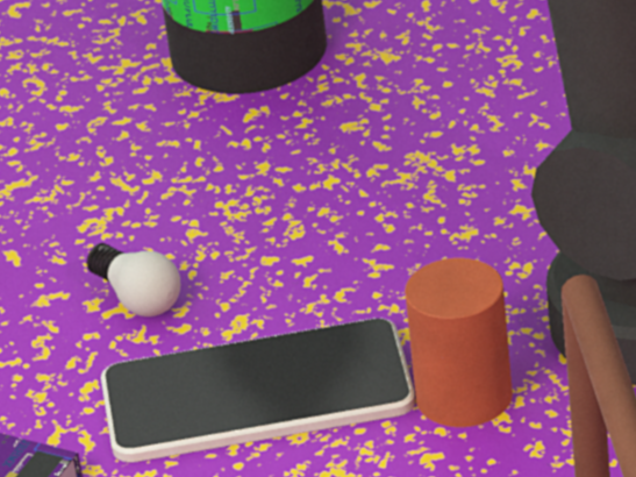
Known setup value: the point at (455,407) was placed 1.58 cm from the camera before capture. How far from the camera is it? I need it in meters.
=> I think there's been a mix-up: it looks like 1.58 m, not 1.58 cm.
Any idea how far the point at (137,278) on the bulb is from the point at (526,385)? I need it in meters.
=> 0.2 m
